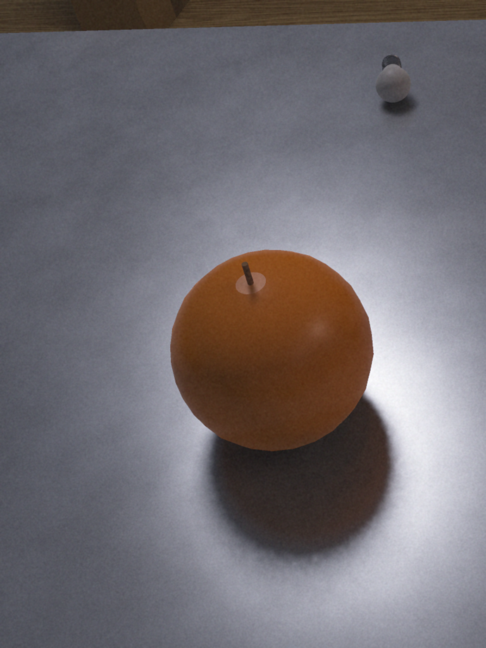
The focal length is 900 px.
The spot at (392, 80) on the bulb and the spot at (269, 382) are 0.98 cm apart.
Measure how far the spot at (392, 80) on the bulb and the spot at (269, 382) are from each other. 0.98 cm can't be right. It looks like about 26.9 cm.
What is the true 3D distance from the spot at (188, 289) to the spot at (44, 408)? 9.7 cm
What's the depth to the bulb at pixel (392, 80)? 53 cm
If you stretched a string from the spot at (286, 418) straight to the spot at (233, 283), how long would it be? 5.6 cm
